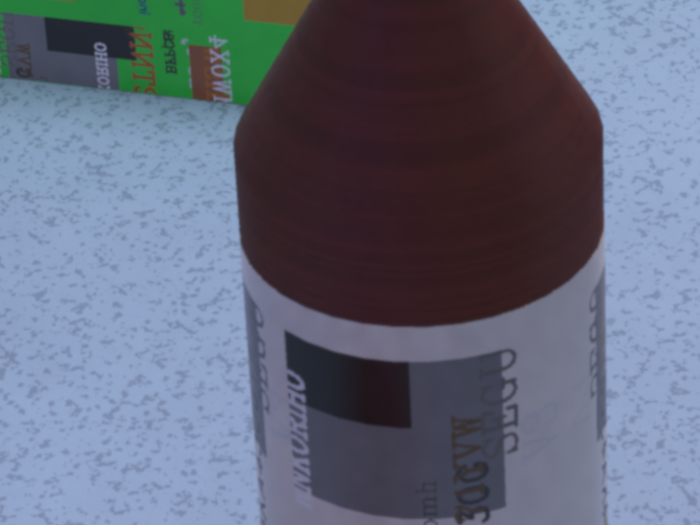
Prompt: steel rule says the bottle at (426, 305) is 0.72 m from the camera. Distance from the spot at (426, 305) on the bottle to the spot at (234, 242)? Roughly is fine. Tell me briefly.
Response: 0.24 m

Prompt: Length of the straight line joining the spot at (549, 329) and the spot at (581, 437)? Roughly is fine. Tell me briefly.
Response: 0.03 m

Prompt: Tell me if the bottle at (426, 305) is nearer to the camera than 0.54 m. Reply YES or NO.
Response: NO.

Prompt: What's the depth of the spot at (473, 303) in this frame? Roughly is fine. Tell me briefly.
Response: The depth is 0.72 m.

